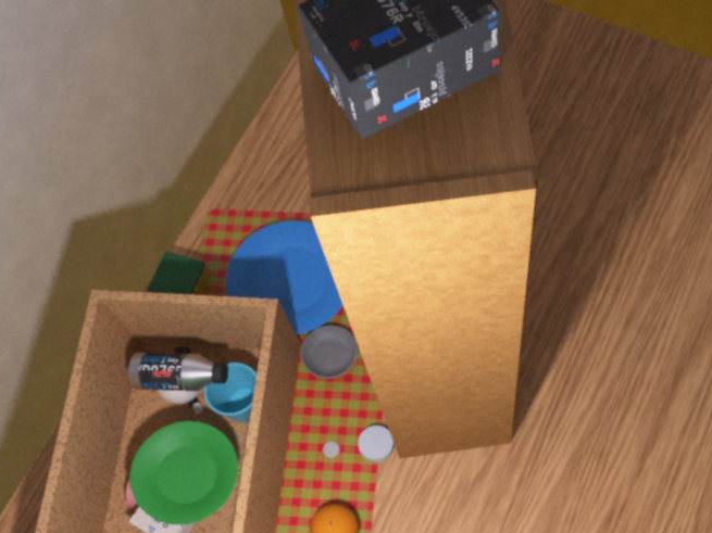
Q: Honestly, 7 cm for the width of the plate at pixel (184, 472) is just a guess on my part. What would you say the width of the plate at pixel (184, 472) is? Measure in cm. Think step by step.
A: Distance from the camera ≈ 123.0 cm
Endpoints: (145, 511), (222, 434)
Apparent span = √((222 − 145)² + (511 − 434)²) = 109 px
Focal length ≈ 910 px
True span = distance from the camera × apparent span / focal length = 123.0 × 109 / 910 = 14.7 cm
